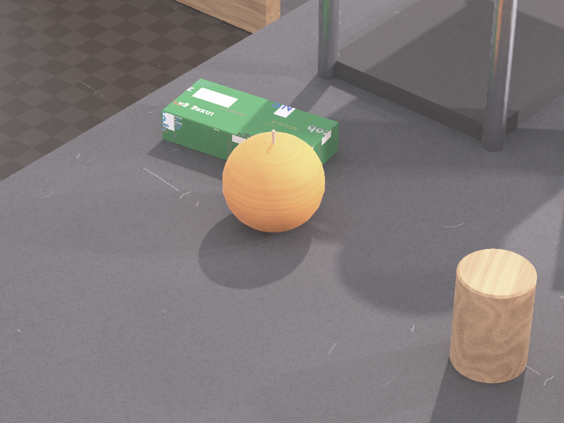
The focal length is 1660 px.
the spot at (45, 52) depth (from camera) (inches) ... 114.9
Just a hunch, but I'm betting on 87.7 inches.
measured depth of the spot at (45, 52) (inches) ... 114.9
